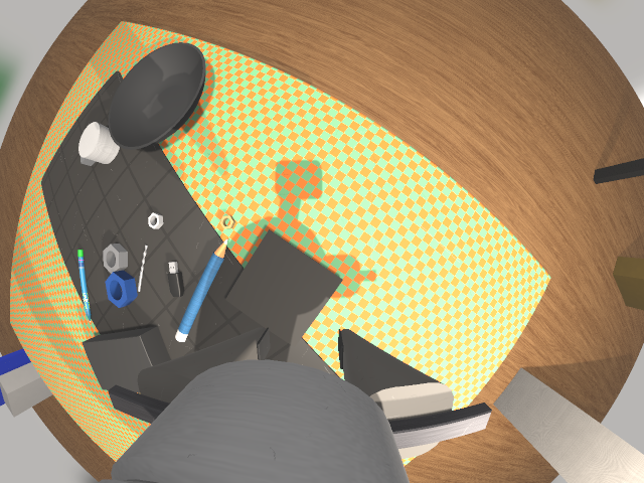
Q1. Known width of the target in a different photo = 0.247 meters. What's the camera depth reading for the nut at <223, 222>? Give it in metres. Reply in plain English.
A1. 0.242 meters or so.

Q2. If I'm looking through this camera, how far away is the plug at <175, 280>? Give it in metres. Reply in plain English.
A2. The depth is 0.236 meters.

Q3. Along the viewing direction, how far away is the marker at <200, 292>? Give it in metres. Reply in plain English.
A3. 0.233 meters from the camera.

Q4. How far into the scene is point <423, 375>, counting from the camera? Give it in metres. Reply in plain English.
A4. 0.066 meters.

